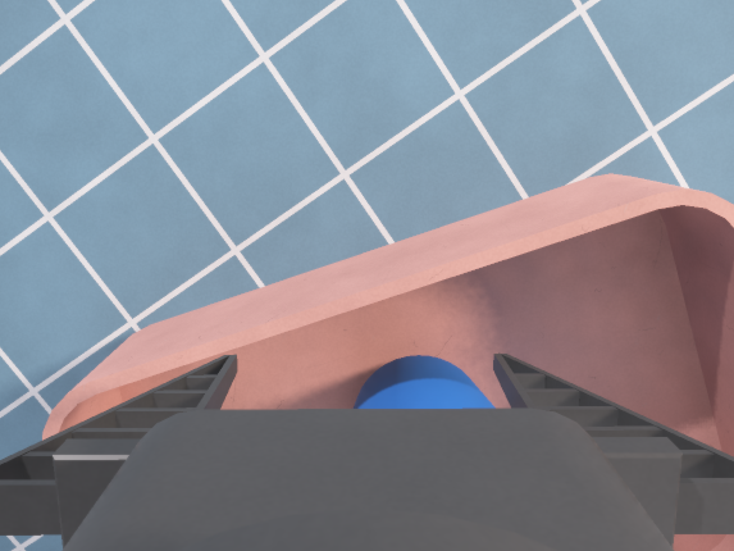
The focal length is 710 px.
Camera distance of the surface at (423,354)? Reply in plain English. 25cm.
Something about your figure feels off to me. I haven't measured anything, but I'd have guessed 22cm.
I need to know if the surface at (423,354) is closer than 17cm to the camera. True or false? False
